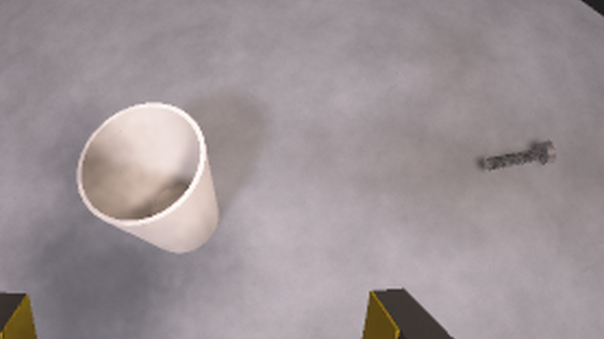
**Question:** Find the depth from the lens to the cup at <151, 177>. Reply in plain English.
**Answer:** Approximately 34.9cm.

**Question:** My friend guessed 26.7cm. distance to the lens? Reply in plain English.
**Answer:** Around 34.9cm.

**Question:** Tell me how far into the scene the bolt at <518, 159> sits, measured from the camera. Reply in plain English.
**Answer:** 35.7cm.

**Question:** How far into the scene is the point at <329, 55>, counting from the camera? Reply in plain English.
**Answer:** The camera is 42.8cm from the point at <329, 55>.

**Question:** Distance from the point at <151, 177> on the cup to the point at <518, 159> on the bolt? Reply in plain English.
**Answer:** Roughly 29.5cm in a straight line.

